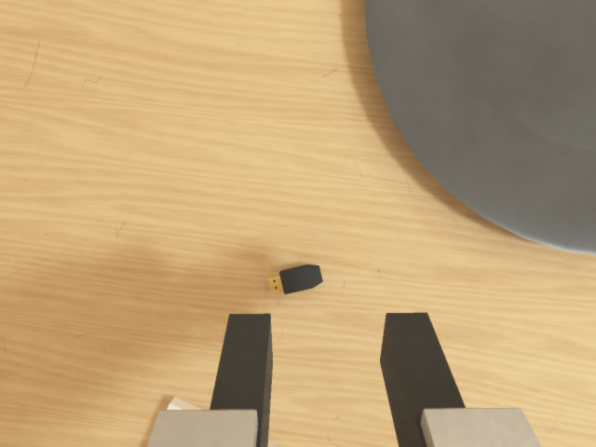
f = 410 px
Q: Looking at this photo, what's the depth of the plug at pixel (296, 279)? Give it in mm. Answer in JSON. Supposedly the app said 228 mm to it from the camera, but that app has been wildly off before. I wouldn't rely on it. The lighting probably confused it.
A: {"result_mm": 214}
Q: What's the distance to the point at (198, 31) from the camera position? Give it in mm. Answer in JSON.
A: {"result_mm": 220}
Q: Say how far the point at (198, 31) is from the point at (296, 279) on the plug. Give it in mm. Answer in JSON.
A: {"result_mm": 142}
